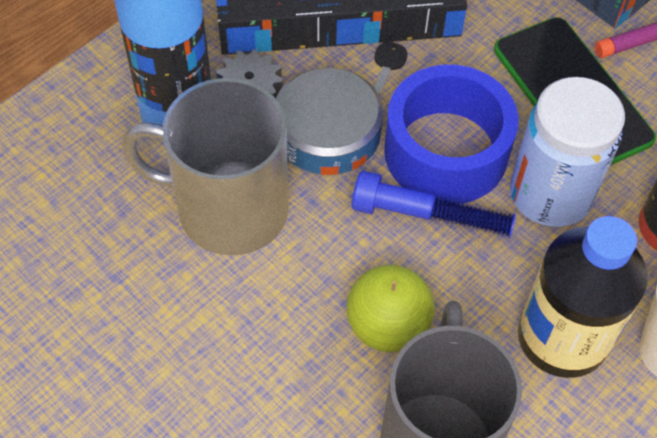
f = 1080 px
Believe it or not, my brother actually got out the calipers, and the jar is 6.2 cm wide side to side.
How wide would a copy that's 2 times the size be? 12.4 cm
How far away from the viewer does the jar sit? approx. 73.9 cm
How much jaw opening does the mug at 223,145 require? approx. 10 cm
